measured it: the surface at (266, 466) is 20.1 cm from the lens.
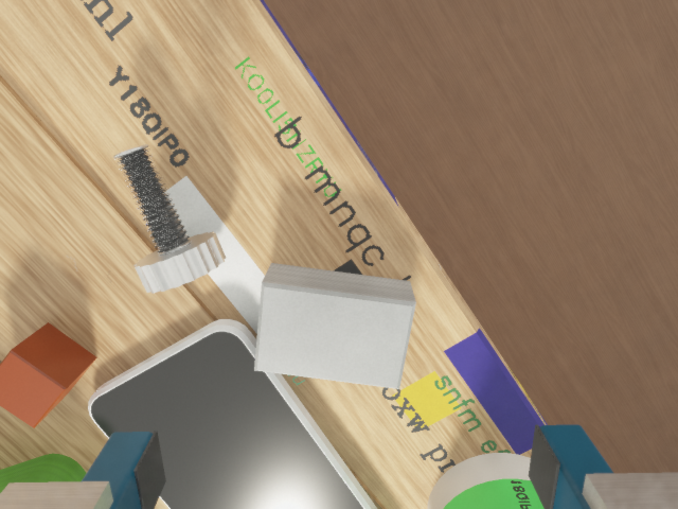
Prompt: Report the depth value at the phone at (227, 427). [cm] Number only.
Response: 19.6

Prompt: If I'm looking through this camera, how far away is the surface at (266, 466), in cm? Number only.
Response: 20.1

